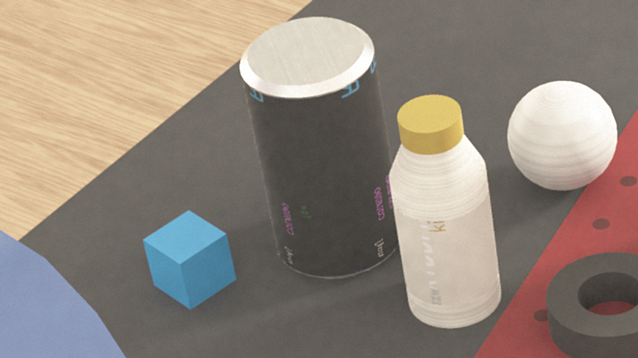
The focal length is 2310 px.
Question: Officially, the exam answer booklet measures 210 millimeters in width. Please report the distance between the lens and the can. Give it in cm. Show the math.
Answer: Real size ≈ 6.5 cm
Endpoints: (258, 160), (387, 135)
Size in pixels = √((387 - 258)² + (160 - 135)²) = 131 px
Distance = focal length · real size / size in pixels = 2310 · 6.5 / 131 = 114.6 cm
